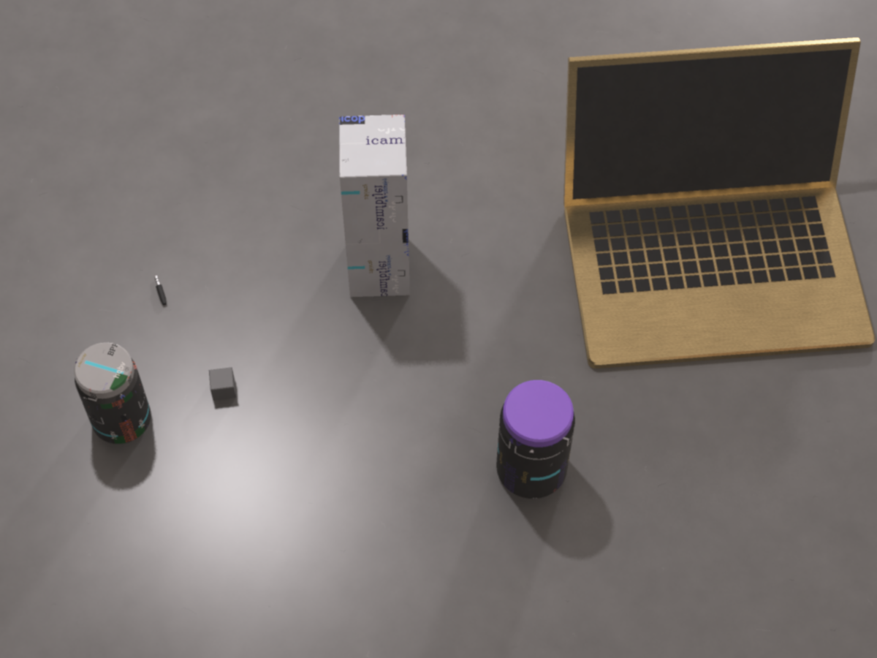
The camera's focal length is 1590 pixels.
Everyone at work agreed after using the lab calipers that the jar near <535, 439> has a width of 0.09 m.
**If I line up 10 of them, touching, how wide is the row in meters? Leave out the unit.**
0.9

